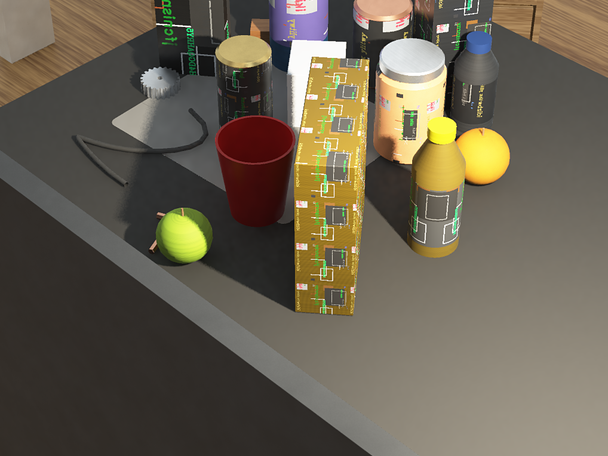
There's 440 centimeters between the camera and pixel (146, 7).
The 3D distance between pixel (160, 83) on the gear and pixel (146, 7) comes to 221 centimeters.
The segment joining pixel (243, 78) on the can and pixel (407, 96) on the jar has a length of 25 centimeters.
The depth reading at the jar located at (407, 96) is 204 centimeters.
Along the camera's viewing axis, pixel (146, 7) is 440 centimeters out.
